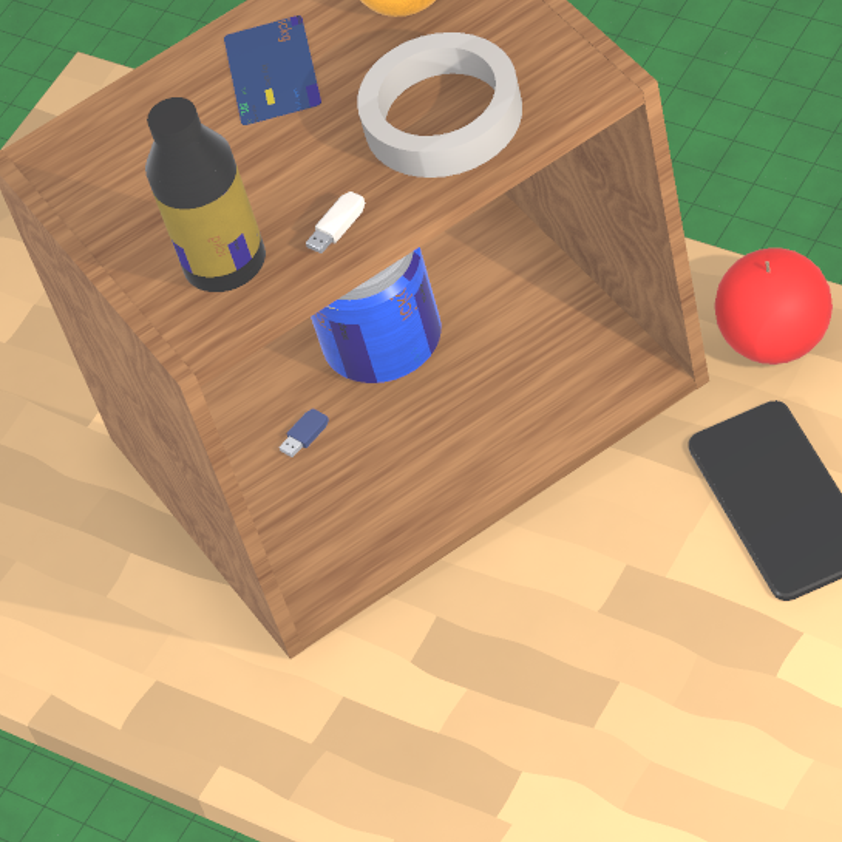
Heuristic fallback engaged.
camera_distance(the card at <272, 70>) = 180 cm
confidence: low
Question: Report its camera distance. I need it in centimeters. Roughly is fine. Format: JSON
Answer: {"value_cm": 197}

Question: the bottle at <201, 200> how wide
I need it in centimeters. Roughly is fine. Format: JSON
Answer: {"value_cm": 5}

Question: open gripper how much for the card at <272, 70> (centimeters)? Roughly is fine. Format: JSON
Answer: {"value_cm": 5}

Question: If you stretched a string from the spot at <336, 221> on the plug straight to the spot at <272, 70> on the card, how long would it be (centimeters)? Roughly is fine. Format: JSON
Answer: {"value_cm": 16}

